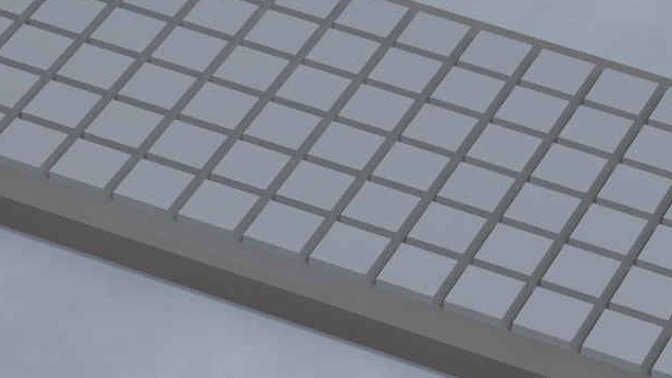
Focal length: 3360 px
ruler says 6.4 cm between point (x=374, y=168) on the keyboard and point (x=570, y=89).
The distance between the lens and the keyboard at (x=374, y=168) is 90.8 cm.
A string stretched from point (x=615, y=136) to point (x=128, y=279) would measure 13.9 cm.
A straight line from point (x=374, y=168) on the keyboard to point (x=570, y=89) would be 6.4 cm long.
